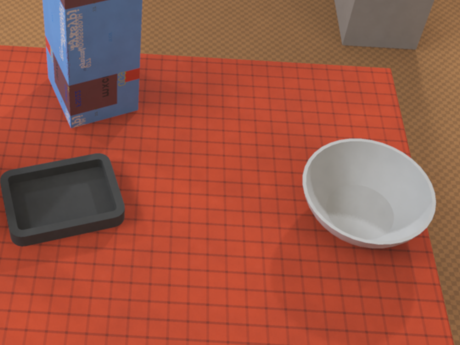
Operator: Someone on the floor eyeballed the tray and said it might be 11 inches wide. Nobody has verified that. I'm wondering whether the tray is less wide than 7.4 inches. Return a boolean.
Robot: true
